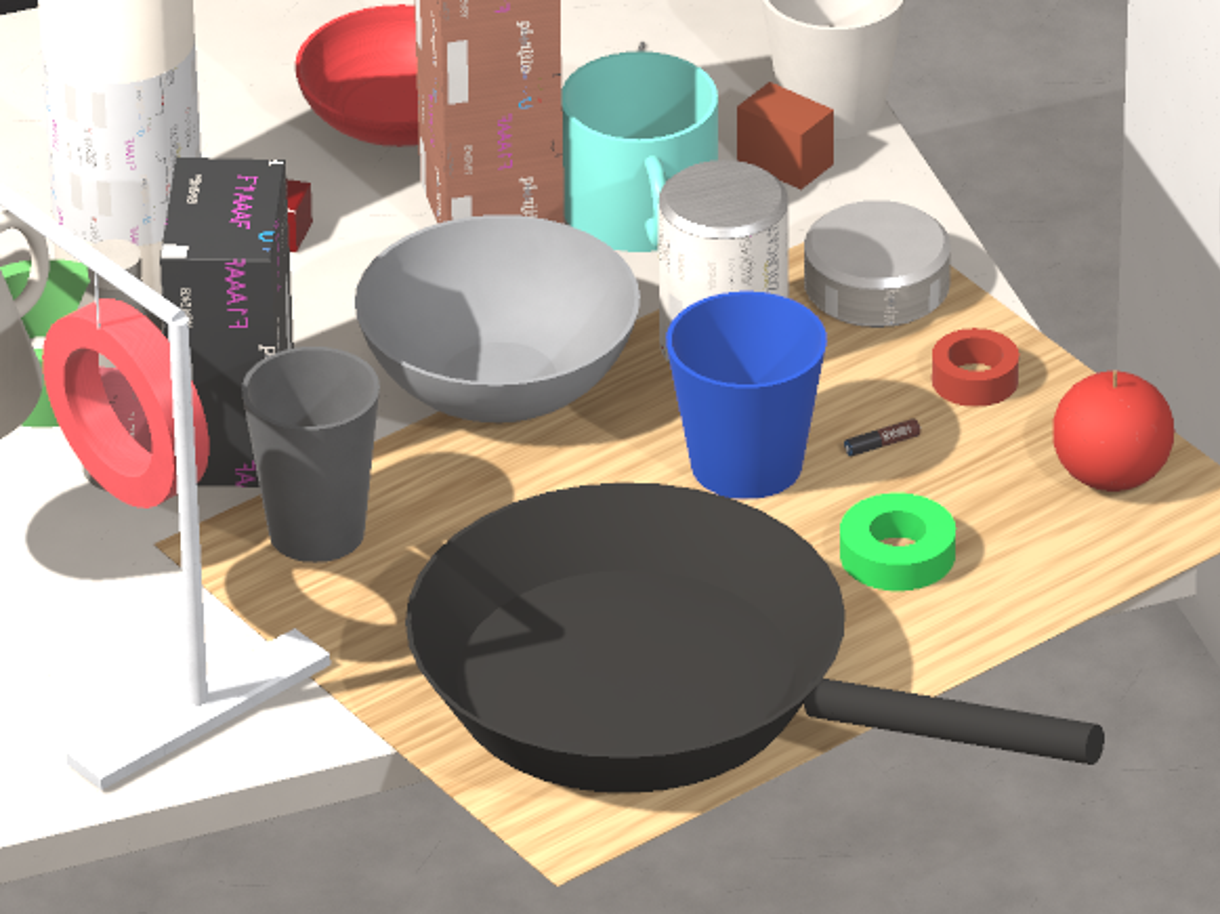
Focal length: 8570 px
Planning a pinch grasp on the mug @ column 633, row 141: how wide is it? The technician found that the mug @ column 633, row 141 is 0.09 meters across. 0.09 meters
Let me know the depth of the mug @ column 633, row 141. approx. 5.01 meters
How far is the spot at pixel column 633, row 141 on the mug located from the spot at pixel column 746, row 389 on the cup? approx. 0.26 meters
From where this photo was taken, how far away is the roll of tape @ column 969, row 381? approx. 4.93 meters
